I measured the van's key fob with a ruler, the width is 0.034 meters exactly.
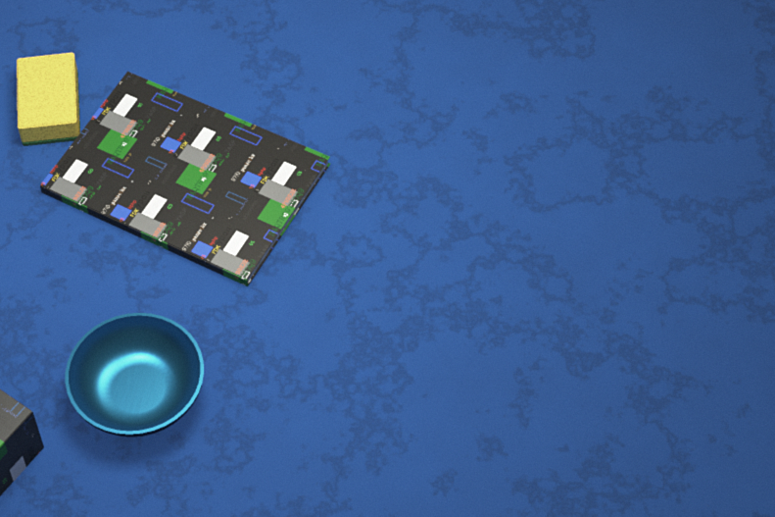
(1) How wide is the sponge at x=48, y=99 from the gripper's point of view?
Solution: Something like 0.06 meters.
